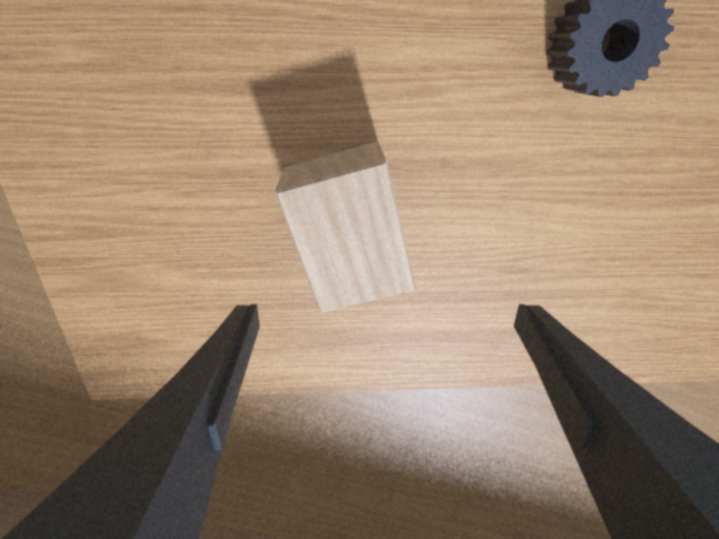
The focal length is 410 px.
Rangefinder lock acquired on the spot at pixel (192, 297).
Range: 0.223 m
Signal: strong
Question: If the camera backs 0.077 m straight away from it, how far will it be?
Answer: 0.3 m

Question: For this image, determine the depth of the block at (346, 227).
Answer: Approx. 0.167 m

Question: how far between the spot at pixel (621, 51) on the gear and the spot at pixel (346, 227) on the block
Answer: Approx. 0.131 m

